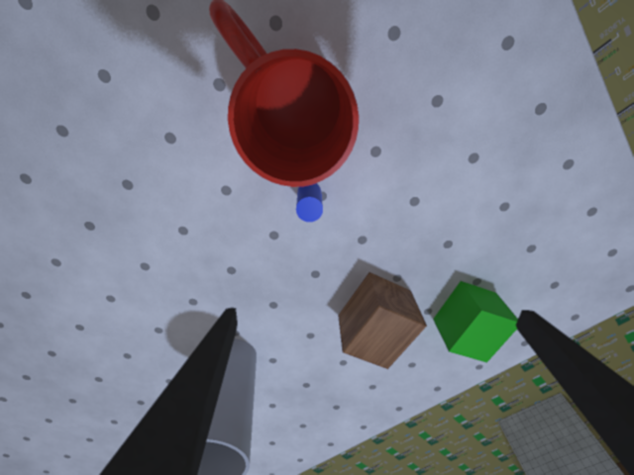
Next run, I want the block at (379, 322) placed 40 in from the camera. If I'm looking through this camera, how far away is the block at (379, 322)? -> 10.8 in
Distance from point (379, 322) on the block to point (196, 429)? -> 8.8 in
